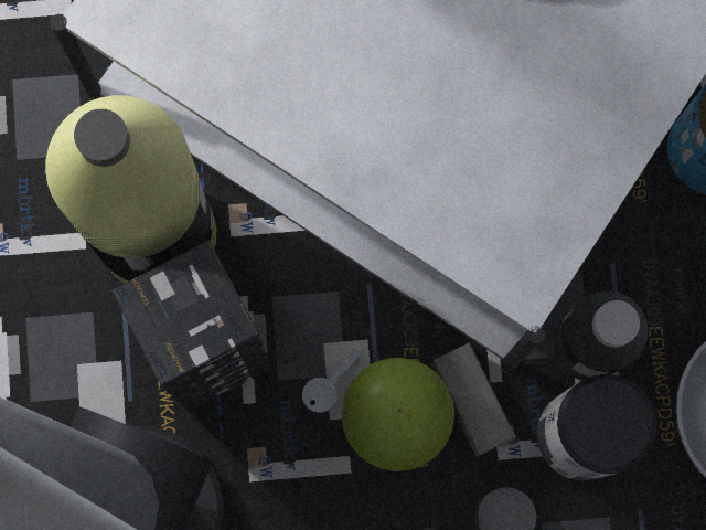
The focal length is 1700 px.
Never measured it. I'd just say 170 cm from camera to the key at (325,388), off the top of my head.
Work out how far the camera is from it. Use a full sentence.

The key at (325,388) has a depth from the camera of 124.2 cm.

